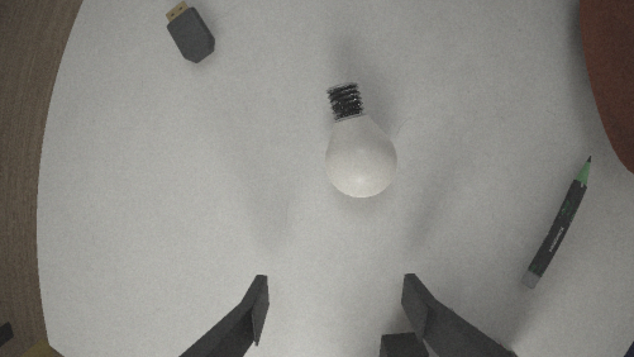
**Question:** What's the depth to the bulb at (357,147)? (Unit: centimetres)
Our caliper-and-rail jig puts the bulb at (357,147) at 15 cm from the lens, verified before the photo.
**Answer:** 15 cm.

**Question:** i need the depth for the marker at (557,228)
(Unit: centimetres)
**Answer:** 18.3 cm.

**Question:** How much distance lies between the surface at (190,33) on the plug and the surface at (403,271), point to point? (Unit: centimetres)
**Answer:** 22.1 cm.

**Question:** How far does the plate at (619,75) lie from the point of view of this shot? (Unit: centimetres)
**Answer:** 16.8 cm.

